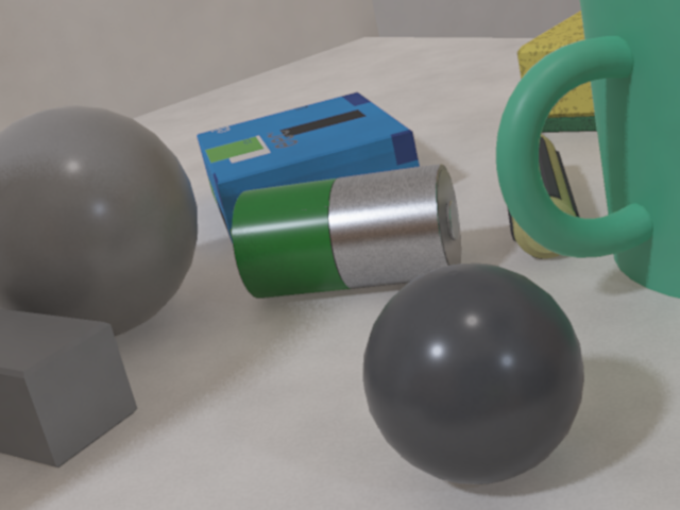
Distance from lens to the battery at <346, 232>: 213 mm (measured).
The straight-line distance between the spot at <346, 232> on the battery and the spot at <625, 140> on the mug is 58 mm.
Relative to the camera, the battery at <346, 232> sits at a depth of 213 mm.
